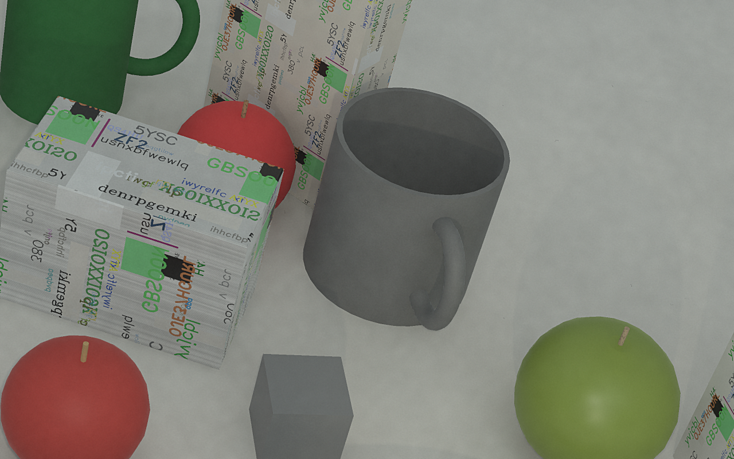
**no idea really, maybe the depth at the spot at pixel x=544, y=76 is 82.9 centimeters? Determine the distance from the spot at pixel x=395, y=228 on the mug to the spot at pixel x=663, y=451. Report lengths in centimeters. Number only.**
17.6

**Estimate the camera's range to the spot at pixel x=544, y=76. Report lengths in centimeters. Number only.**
109.3

